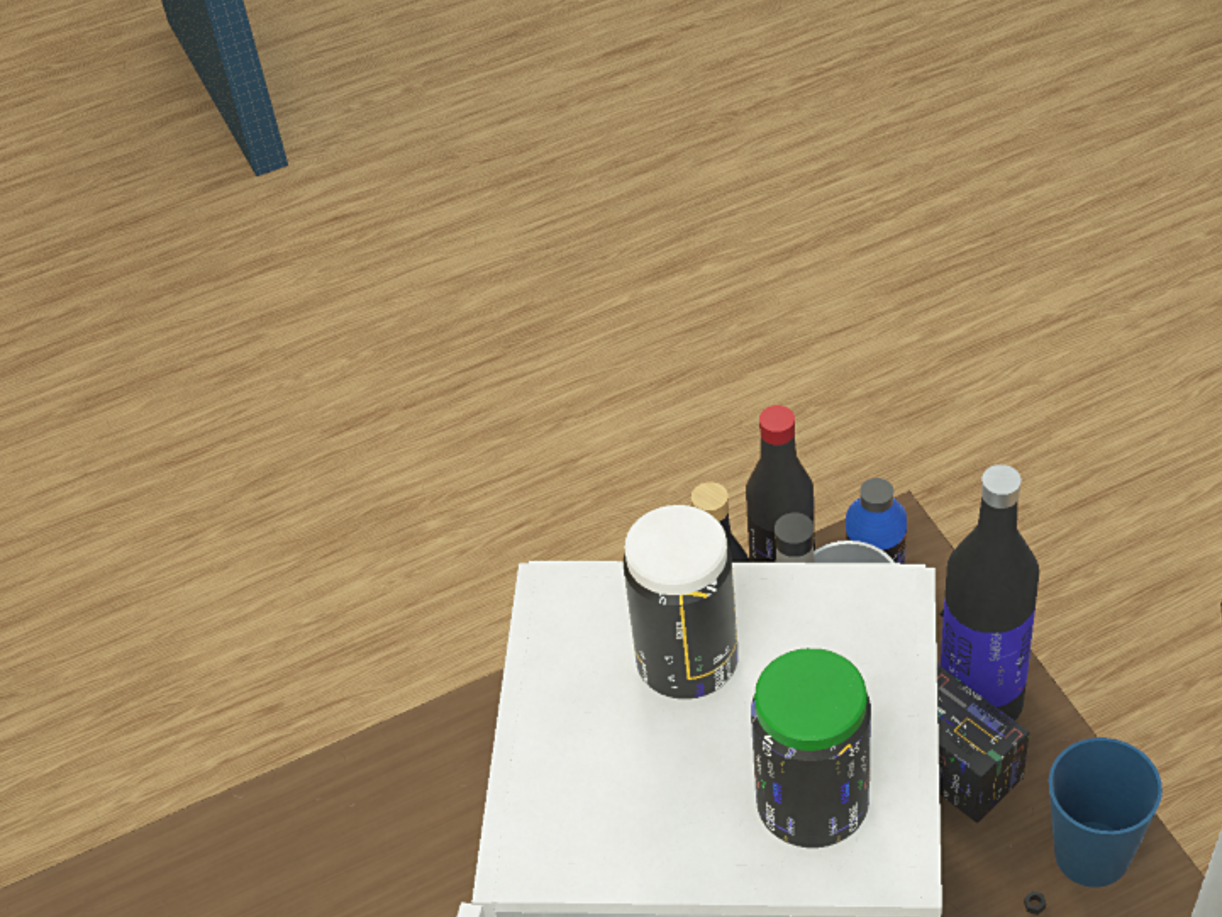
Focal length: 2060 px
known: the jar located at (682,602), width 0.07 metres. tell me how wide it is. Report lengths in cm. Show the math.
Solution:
Actual size ~ 7.0 cm (from the question)
So the width is 7.0 cm.
